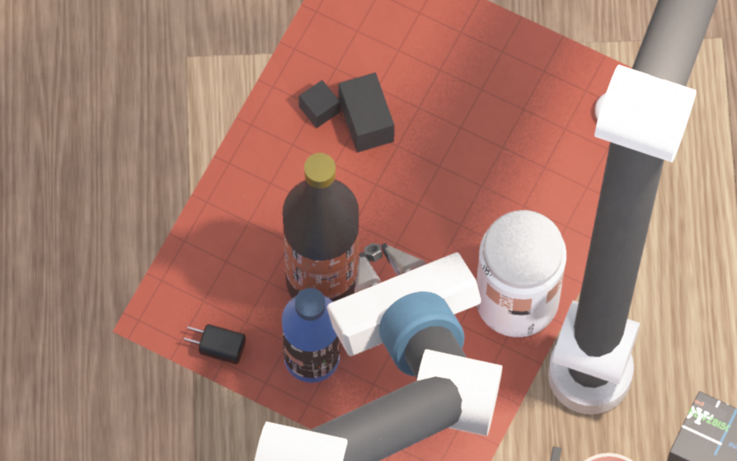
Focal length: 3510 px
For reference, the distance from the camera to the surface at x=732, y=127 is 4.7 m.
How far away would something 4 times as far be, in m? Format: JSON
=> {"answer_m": 18.8}
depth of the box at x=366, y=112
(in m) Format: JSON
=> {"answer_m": 3.7}
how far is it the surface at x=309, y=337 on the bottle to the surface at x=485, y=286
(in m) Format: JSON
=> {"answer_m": 0.19}
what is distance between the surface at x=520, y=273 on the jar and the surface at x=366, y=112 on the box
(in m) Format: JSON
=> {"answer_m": 0.29}
